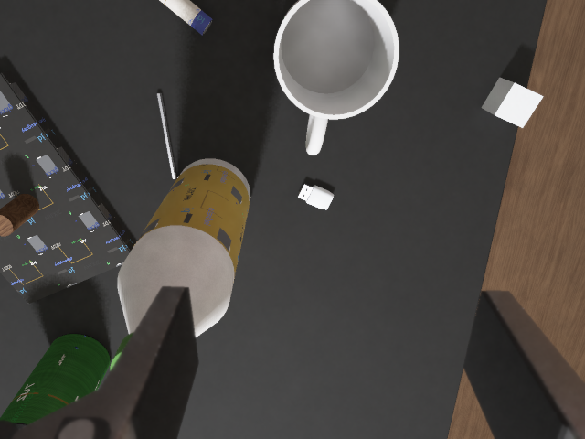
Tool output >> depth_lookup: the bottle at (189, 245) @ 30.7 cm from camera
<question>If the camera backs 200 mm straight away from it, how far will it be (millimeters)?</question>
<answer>507 mm.</answer>
